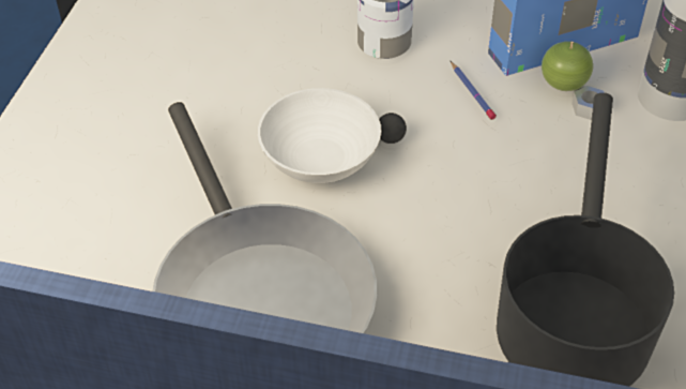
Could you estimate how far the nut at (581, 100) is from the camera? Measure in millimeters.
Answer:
roughly 1338 millimeters
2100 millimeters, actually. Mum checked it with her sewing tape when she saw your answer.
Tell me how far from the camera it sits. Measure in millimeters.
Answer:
2100 millimeters
